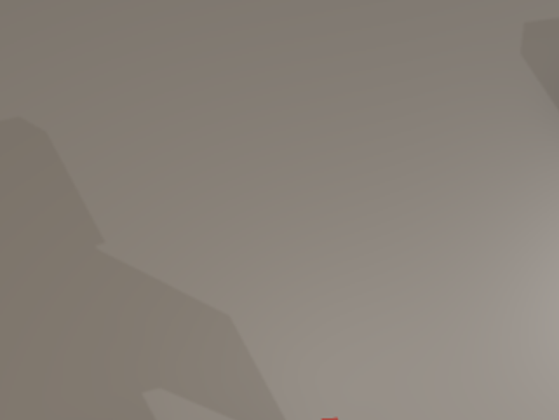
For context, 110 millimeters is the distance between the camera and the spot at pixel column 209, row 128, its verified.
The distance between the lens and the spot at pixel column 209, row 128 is 110 millimeters.
